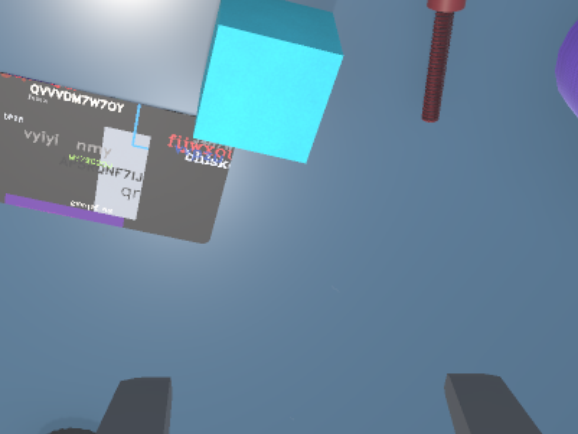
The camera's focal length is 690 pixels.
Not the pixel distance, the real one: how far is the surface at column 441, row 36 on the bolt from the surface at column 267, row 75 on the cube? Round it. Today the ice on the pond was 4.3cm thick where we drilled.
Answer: 6cm
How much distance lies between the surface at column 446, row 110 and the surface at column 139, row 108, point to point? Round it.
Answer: 11cm
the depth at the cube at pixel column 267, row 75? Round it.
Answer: 20cm
